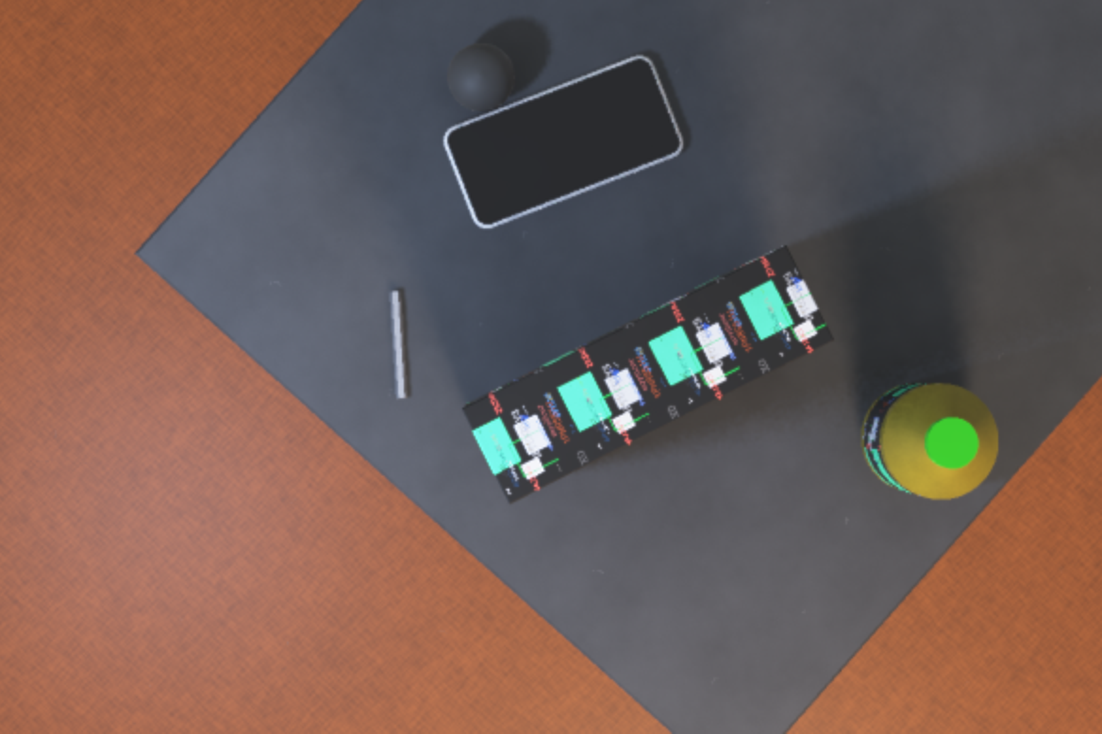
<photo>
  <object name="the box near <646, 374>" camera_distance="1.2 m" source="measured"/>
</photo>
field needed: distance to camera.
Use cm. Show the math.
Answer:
Depth ≈ 120.0 cm, as given
So the depth is 120.0 cm.
